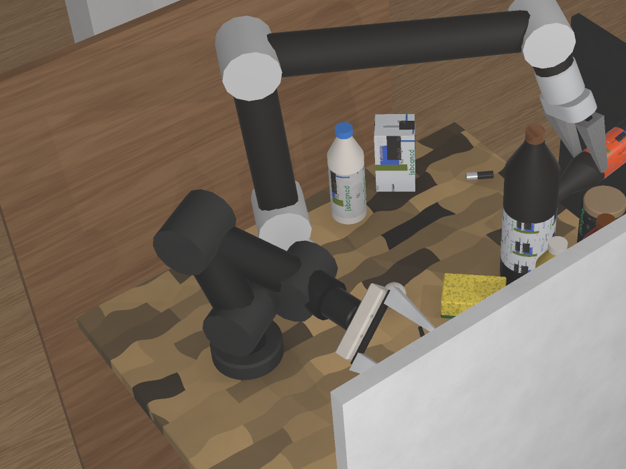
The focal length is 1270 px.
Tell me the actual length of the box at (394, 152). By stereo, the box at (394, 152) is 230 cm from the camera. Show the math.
Depth: about 230.0 cm, as given
Endpoints: (394, 114), (394, 191)
Size in the image = 191 - 114 = 77 px
Actual size = depth * size in the image / focal length = 230.0 * 77 / 1270 = 13.9 cm
